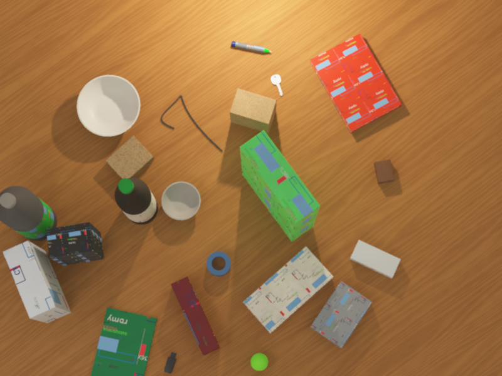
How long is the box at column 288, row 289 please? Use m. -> ~0.19 m
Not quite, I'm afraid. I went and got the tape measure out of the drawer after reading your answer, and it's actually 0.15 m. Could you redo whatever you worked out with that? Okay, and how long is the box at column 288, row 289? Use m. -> 0.15 m
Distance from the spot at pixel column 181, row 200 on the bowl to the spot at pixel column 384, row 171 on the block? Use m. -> ~0.38 m
